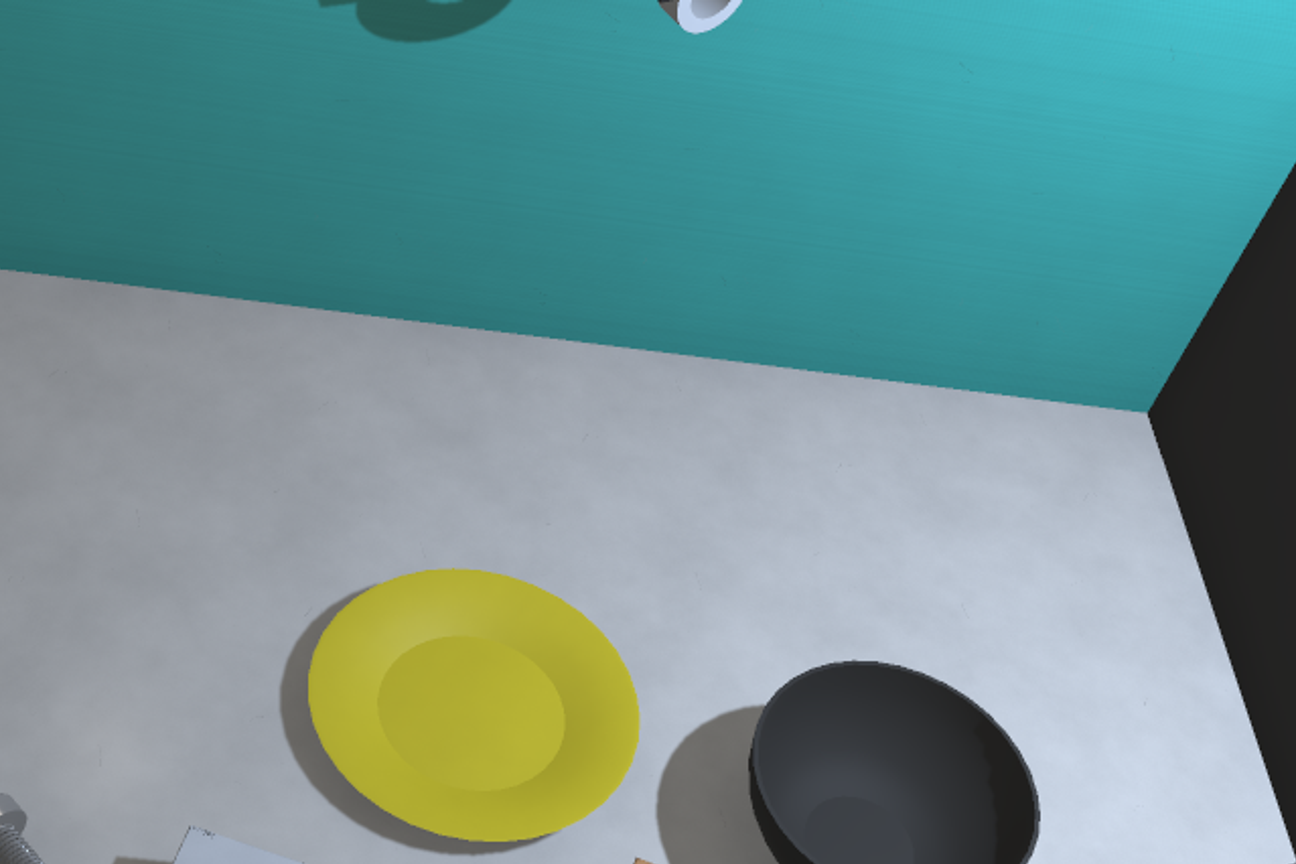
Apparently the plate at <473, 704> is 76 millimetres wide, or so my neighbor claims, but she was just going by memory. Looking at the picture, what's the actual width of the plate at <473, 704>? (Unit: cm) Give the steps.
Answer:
Distance ≈ 116.5 cm
Edge pixels: (325, 630), (622, 779)
Size in the image = √((622 - 325)² + (779 - 630)²) = 332 px
Focal length ≈ 1950 px
True size = distance · size in the image / focal length = 116.5 · 332 / 1950 = 19.8 cm
